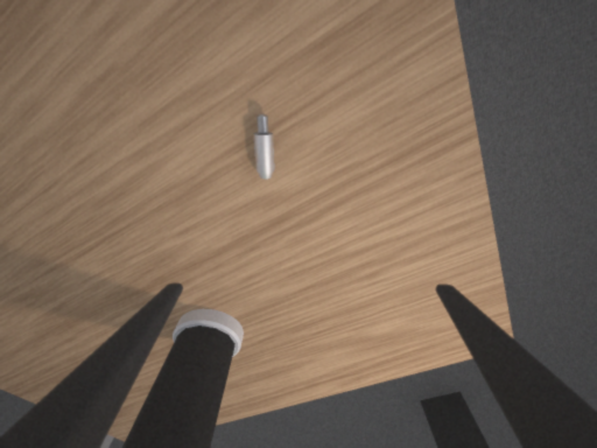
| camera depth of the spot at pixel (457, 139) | 7.7 inches |
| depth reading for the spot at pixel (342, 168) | 8.3 inches |
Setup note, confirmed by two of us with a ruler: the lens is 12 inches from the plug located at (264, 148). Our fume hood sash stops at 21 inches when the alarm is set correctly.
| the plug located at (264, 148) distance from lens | 12 inches |
